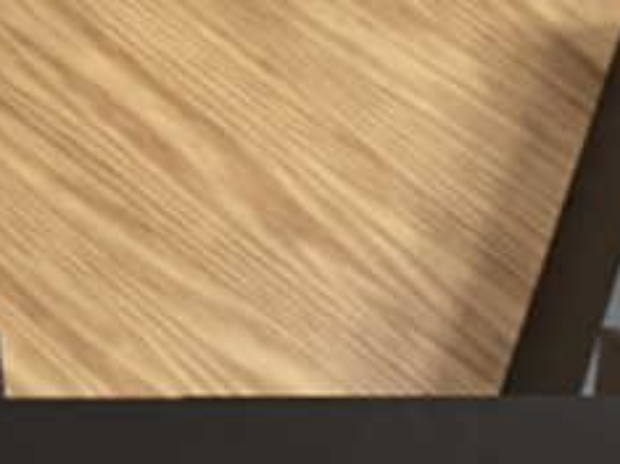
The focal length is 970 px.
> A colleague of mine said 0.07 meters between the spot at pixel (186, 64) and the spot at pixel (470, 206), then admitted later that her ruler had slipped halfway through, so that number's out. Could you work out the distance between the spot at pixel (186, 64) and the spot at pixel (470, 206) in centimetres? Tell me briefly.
It comes to 9.7 cm.
